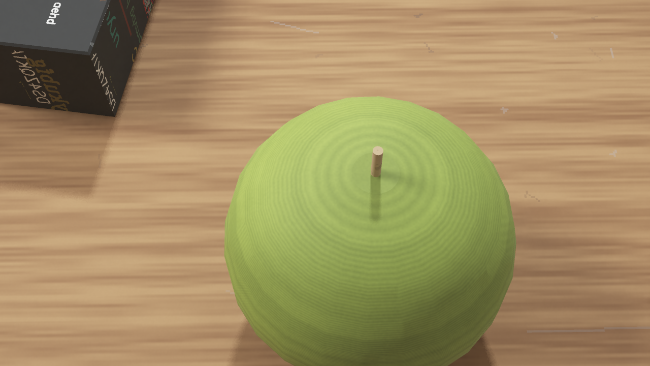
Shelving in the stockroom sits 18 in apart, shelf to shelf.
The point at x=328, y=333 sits 8 in from the camera.
